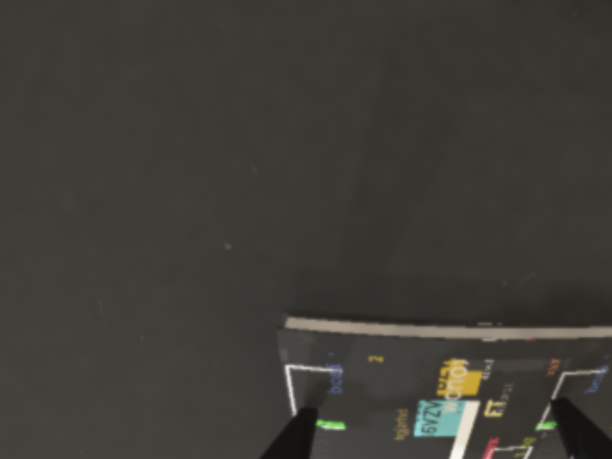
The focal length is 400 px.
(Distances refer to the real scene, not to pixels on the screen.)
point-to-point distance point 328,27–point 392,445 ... 5.7 in.
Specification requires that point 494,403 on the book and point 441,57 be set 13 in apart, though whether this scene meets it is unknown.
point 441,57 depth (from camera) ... 3.4 in.
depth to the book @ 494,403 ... 4.7 in.
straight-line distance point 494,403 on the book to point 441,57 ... 4.5 in.
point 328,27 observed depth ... 3.6 in.
